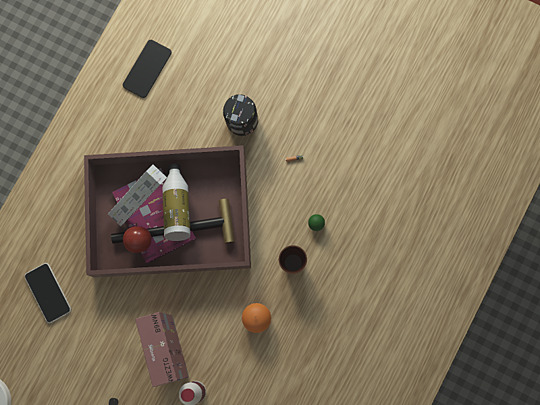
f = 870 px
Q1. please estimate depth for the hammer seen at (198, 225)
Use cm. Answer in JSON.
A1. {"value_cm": 218}

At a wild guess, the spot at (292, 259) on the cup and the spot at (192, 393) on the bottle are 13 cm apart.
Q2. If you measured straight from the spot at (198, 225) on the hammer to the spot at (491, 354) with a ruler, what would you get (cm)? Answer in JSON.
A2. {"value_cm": 134}

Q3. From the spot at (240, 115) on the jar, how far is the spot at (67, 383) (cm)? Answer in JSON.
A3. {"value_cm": 79}

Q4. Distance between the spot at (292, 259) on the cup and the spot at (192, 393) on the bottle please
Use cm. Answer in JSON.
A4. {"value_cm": 42}

